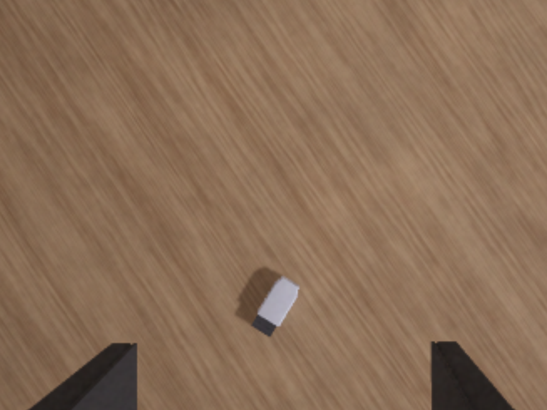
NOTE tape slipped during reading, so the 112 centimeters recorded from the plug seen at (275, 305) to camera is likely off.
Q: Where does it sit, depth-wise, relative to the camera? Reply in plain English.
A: Estimated at 31.4 centimeters.
